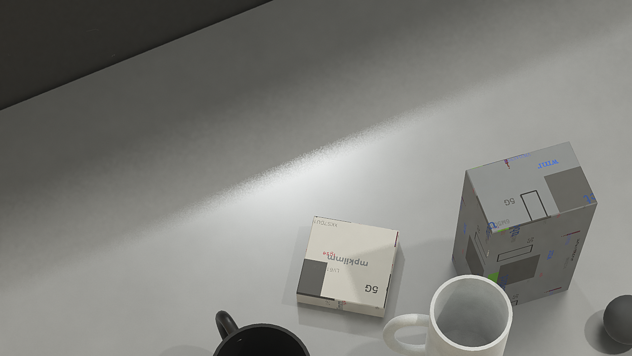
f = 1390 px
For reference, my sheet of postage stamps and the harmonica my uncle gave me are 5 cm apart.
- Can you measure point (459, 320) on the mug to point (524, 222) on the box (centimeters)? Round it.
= 15
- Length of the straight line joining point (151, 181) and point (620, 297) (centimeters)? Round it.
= 44
